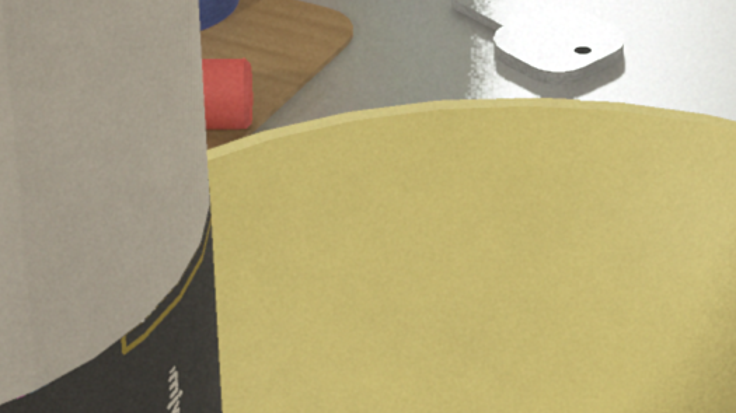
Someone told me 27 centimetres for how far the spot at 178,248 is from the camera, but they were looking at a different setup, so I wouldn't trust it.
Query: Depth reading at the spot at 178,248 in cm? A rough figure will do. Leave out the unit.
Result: 36
